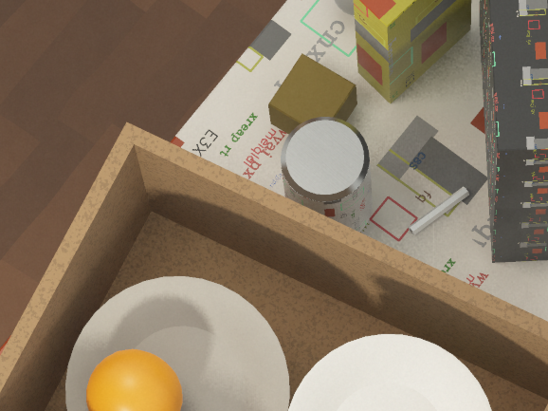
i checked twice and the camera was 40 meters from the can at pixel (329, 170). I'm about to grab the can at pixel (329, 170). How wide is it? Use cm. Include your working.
40 meters can't be right, so I'll go by the picture.
Depth ≈ 275.7 cm
Opposite edges: (283, 144), (371, 185)
Span in pixels = √((371 − 283)² + (185 − 144)²) = 97 px
Focal length ≈ 3710 px
True span = depth × span in pixels ÷ focal length = 275.7 × 97 ÷ 3710 = 7.2 cm
